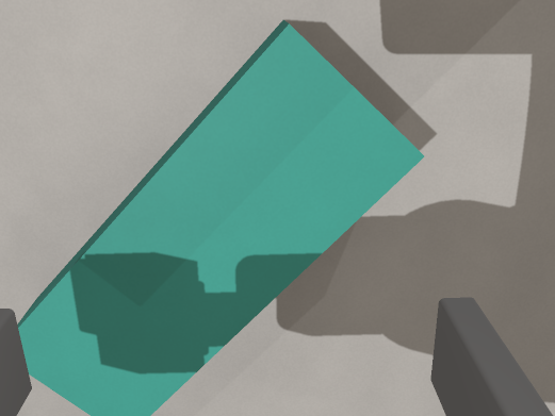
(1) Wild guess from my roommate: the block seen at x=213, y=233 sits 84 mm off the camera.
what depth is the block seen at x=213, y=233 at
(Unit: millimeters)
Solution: The block seen at x=213, y=233 sits about 141 mm away.
